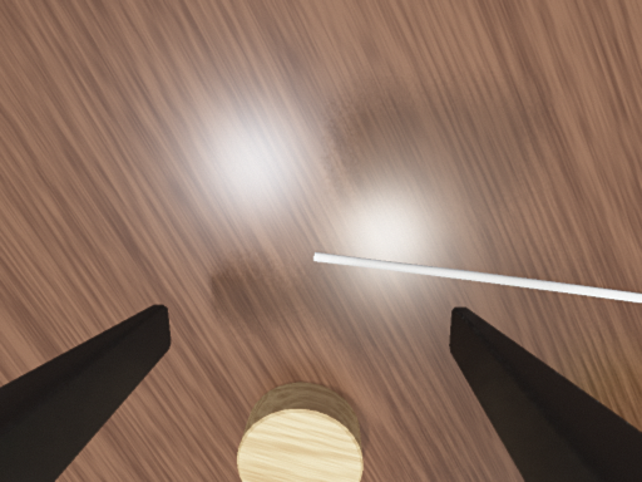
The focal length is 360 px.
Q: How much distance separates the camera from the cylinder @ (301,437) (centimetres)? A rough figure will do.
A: about 15 cm
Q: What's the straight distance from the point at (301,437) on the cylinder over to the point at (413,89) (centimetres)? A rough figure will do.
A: about 14 cm
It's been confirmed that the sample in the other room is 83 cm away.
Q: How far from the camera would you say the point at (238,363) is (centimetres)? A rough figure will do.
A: about 16 cm
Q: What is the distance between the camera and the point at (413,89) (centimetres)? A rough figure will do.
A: about 14 cm
